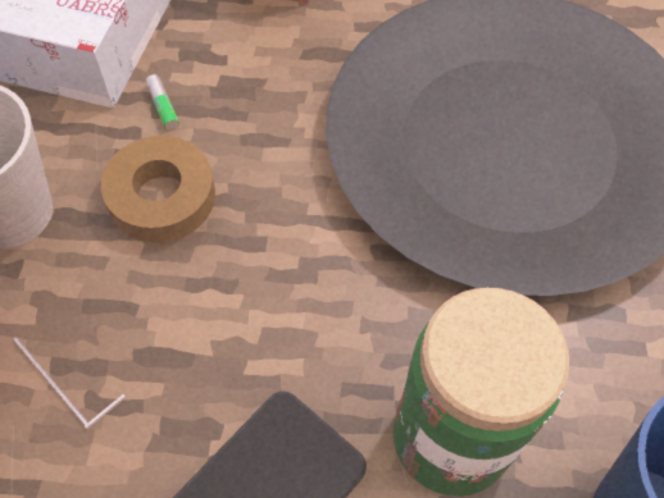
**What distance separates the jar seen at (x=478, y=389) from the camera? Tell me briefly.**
0.336 m or so.

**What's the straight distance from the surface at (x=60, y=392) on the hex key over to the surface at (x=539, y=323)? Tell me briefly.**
0.278 m

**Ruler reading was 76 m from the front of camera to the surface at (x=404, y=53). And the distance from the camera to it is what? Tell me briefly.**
I think there's been a mix-up: it looks like 0.585 m, not 76 m.

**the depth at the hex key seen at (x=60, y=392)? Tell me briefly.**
Roughly 0.466 m.

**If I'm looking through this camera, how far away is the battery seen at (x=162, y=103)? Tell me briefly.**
About 0.562 m.

